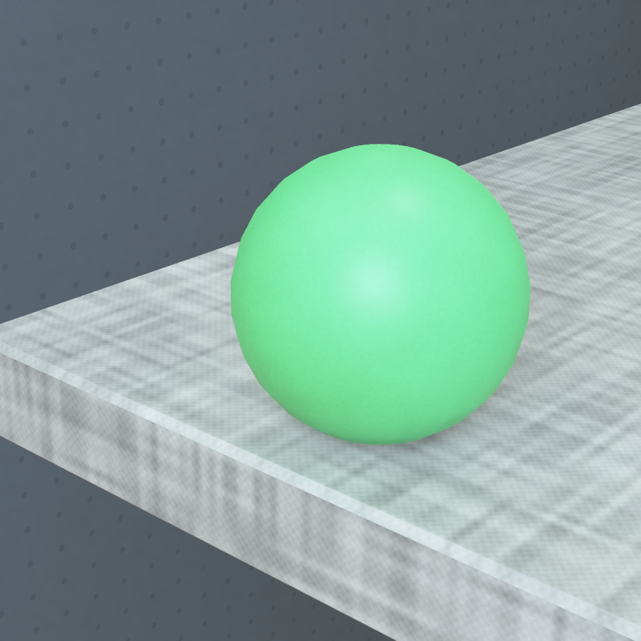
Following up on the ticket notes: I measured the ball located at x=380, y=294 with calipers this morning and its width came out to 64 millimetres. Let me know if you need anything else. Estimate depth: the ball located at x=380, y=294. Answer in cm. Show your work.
True size = 6.4 cm, as given
Edge pixels: (238, 341), (521, 247)
Apparent size = √((521 − 238)² + (341 − 247)²) = 298 px
Focal length ≈ 1300 px
Distance = focal length × true size / apparent size = 1300 × 6.4 / 298 = 27.9 cm
